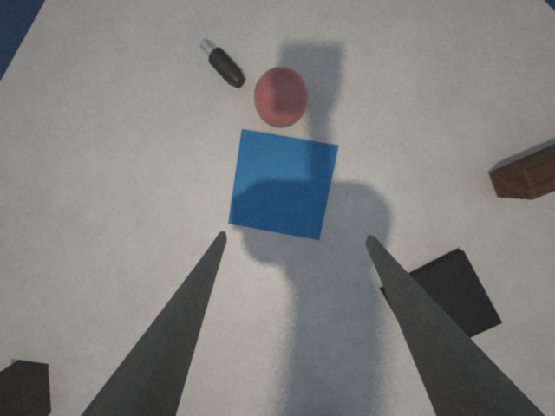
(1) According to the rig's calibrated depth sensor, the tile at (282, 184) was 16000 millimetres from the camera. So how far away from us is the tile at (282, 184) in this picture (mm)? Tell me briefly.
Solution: 16000 millimetres can't be right. It looks like about 173 millimetres.
